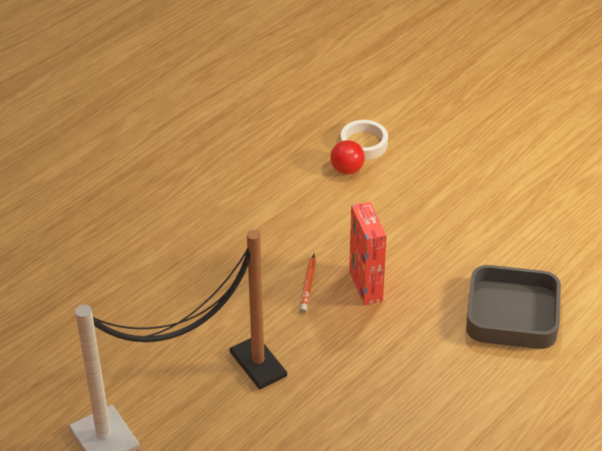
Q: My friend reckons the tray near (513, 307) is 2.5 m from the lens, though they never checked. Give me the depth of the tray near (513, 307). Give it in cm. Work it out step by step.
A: Real span ≈ 16.4 cm
Edge pixels: (468, 301), (559, 311)
Span in the image = √((559 − 468)² + (311 − 301)²) = 92 px
Focal length ≈ 1400 px
Depth = focal length × real span / span in the image = 1400 × 16.4 / 92 = 249.6 cm
